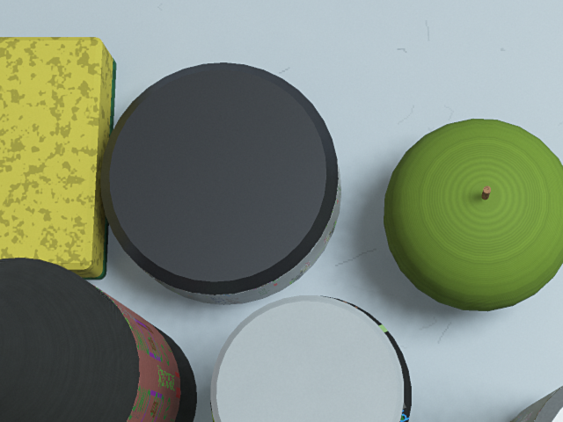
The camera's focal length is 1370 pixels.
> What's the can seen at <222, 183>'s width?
8.7 centimetres or so.
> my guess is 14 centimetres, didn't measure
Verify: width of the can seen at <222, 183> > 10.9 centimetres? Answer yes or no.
No.
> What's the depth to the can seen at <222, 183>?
48.4 centimetres.
